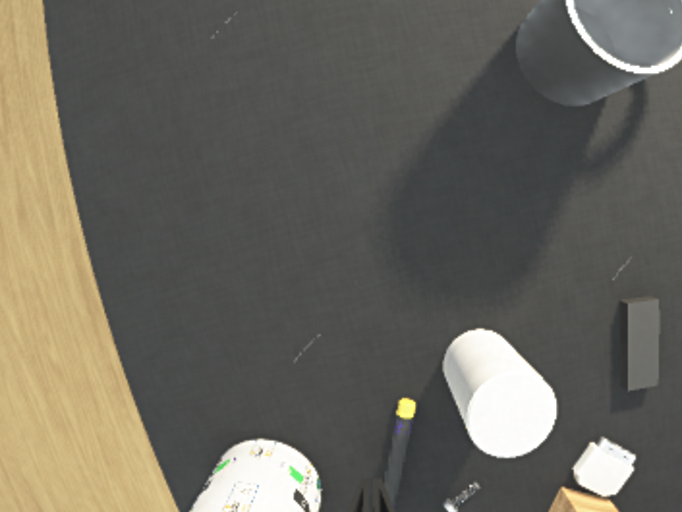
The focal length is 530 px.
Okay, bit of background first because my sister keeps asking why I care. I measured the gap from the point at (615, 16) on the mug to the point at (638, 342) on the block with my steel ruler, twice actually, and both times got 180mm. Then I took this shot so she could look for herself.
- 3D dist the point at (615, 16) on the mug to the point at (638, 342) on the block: 180mm
